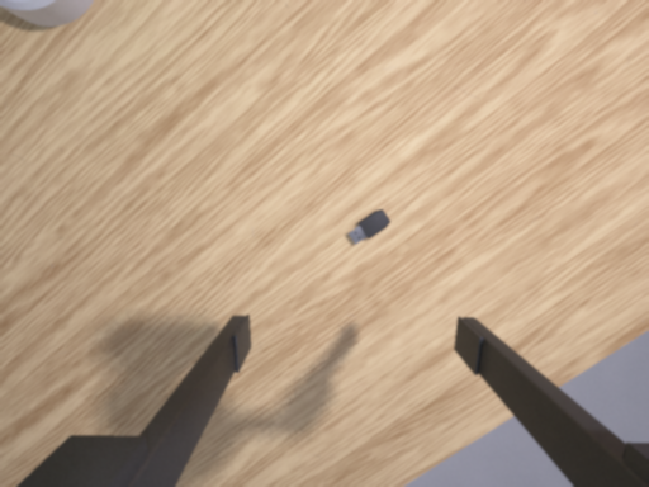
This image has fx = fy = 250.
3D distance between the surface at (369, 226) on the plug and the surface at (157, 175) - 18.3 centimetres
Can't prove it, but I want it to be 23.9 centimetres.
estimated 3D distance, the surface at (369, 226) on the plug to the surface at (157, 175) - 18.3 centimetres
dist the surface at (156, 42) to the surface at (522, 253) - 34.9 centimetres
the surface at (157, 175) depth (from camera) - 21.3 centimetres
